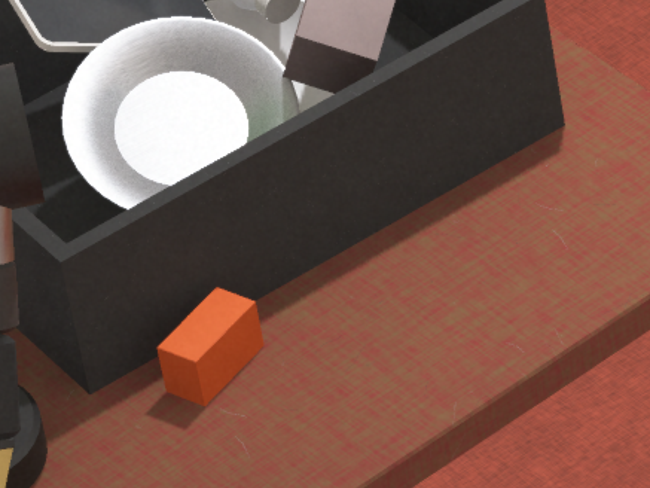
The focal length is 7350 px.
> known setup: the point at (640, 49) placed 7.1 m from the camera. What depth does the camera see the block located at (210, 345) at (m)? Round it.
around 5.4 m
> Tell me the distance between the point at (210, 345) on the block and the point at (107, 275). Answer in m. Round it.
around 0.1 m
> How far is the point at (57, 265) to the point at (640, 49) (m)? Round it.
around 1.8 m
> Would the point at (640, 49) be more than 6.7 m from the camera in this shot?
yes
